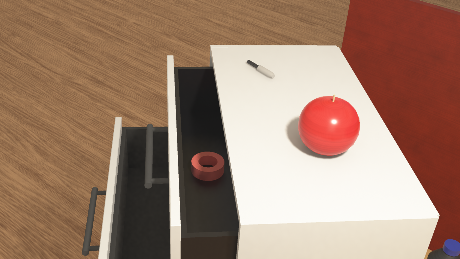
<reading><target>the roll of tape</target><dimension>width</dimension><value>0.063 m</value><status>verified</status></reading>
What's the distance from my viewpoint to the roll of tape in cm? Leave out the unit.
105.2
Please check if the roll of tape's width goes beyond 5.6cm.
Yes.
